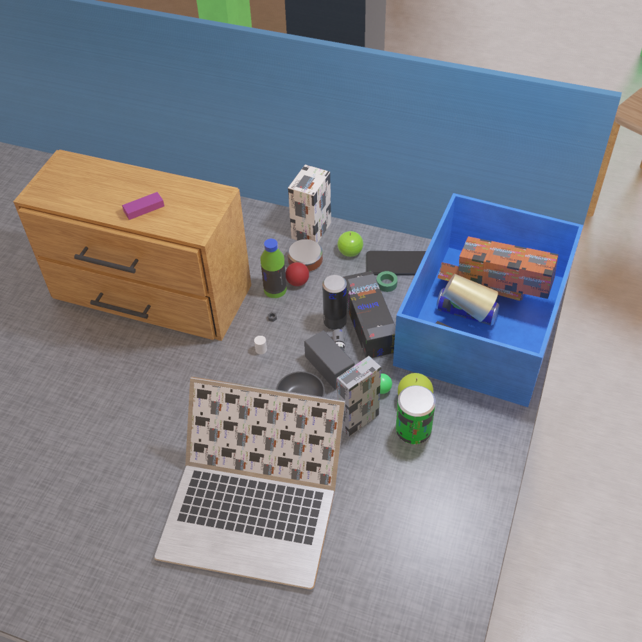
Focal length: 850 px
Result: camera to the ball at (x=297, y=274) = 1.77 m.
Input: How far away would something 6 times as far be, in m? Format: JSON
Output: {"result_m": 10.62}
